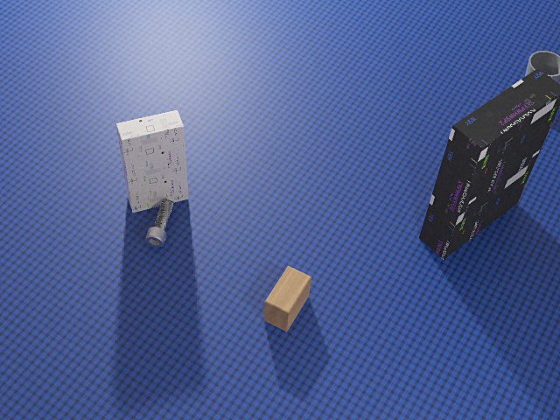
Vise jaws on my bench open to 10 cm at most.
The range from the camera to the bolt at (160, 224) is 139 cm.
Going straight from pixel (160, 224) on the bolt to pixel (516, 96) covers 58 cm.
